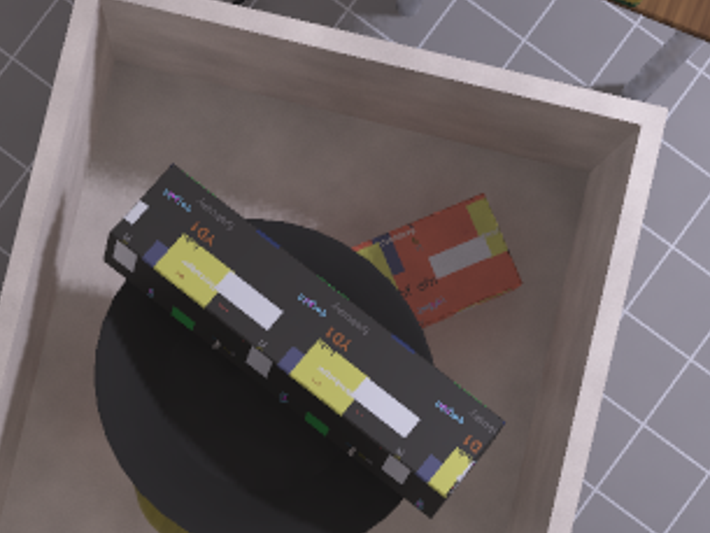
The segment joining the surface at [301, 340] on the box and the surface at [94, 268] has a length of 19 centimeters.
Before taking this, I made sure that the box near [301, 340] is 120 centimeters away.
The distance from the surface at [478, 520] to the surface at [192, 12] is 32 centimeters.
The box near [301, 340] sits 120 centimeters from the camera.
